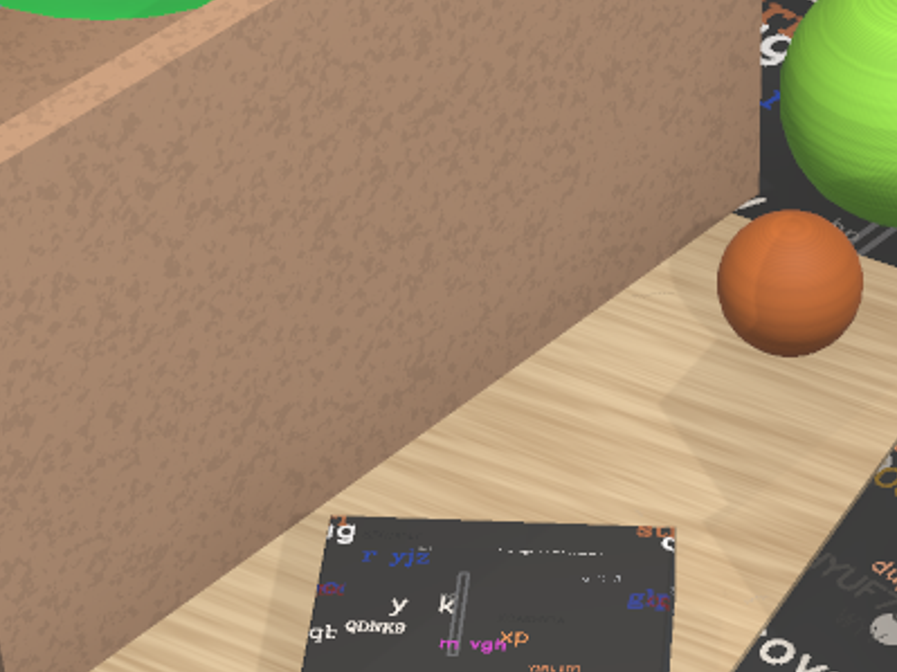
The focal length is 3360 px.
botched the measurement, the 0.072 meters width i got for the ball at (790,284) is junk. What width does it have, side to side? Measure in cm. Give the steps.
Distance from the camera ≈ 96.8 cm
Endpoints: (718, 283), (862, 283)
Apparent span = 862 − 718 = 144 px
Physical span = distance from the camera × apparent span ÷ focal length = 96.8 × 144 ÷ 3360 = 4.1 cm
